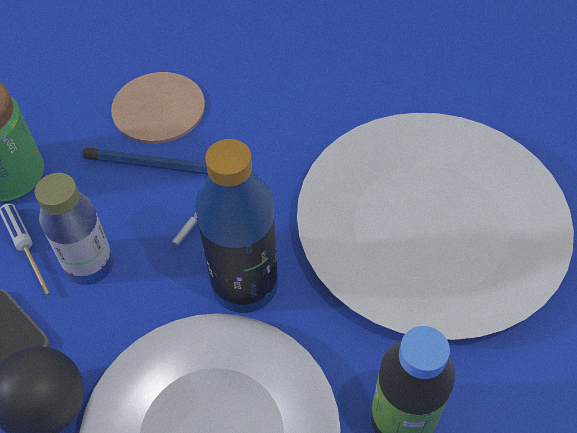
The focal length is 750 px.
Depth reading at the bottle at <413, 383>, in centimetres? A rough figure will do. 47 cm
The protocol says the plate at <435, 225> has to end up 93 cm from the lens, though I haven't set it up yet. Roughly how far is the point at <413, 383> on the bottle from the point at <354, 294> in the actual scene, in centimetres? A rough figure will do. 14 cm
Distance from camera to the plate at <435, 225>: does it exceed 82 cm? no
